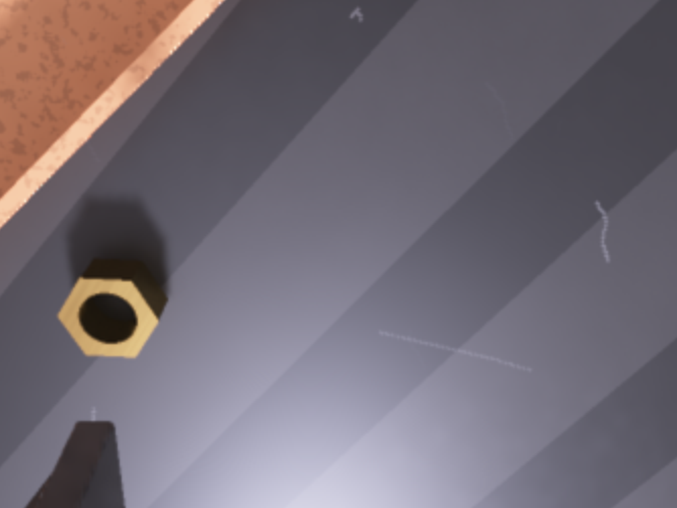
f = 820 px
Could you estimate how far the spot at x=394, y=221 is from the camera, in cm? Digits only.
15
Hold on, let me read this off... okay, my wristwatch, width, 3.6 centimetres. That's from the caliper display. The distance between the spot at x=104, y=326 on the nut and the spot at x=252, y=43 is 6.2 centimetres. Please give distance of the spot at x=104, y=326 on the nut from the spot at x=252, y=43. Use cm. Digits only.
6.2
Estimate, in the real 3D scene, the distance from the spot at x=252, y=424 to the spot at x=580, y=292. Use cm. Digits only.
7.2
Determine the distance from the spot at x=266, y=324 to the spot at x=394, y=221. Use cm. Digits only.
3.3
